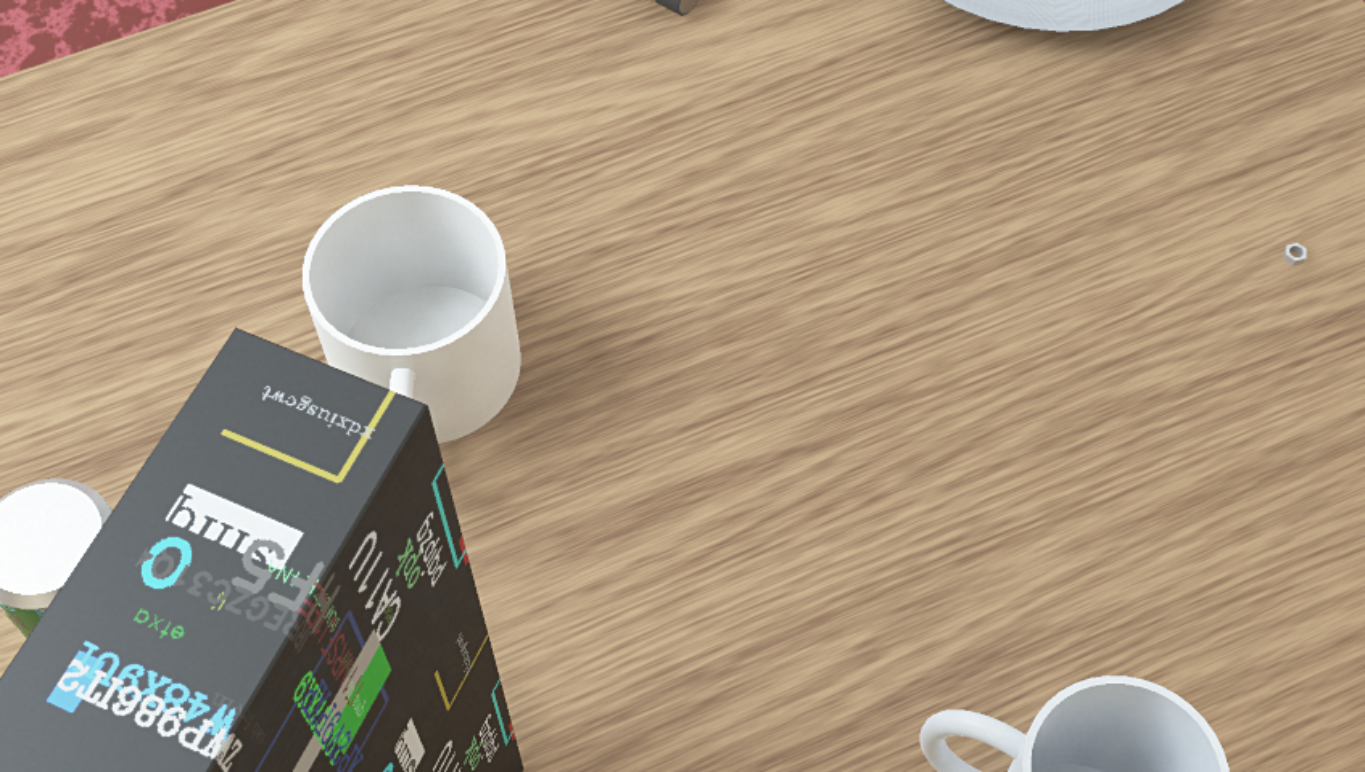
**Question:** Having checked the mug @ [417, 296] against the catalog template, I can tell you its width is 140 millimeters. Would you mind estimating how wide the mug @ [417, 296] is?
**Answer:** 140 millimeters.

